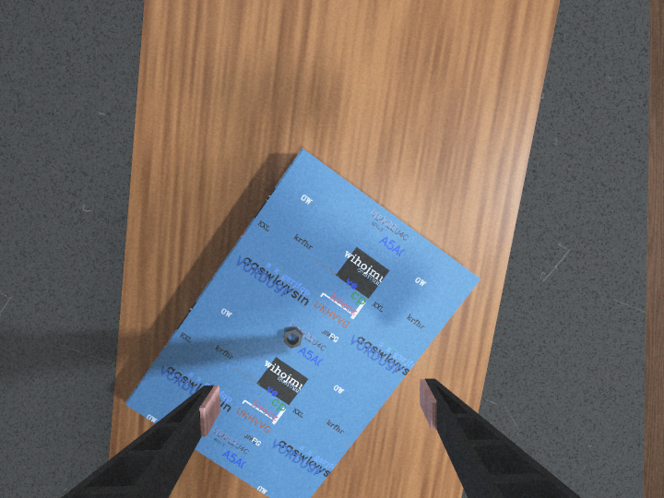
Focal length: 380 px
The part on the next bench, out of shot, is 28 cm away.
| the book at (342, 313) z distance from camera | 21.3 cm. |
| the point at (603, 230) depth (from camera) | 23.2 cm. |
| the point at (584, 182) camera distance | 22.8 cm. |
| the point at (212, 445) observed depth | 22.2 cm. |
